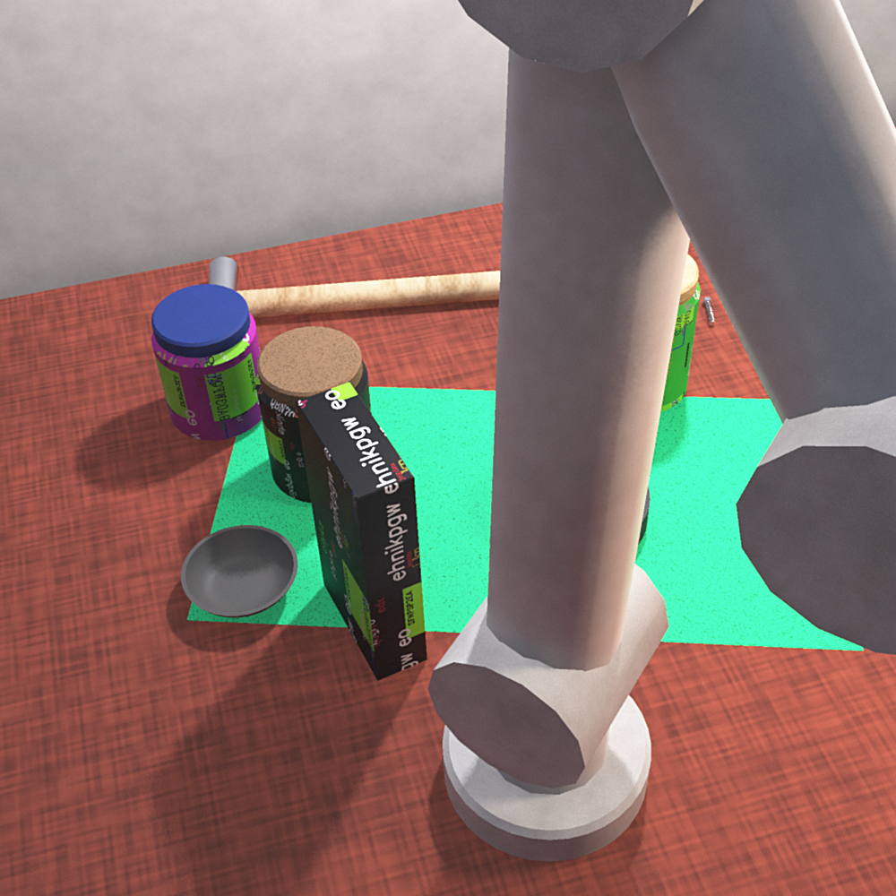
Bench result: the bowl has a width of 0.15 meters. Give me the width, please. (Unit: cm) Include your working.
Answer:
Real span ≈ 15.0 cm (your figure)
No estimate is needed, so the answer is 15.0 cm.
